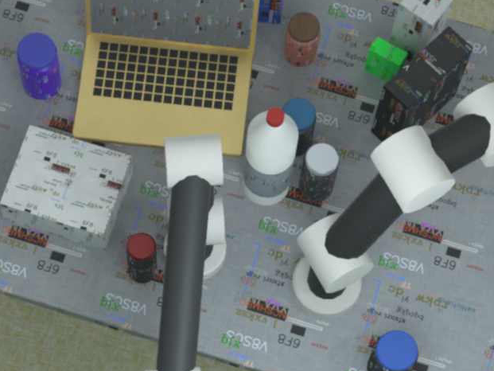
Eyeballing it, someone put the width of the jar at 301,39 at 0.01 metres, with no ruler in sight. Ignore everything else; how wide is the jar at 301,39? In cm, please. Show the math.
Depth ≈ 310.1 cm
Edges: (285, 36), (317, 41)
Apparent size = √((317 - 285)² + (41 - 36)²) = 32 px
Focal length ≈ 1680 px
Physical size = depth · apparent size / focal length = 310.1 · 32 / 1680 = 5.9 cm
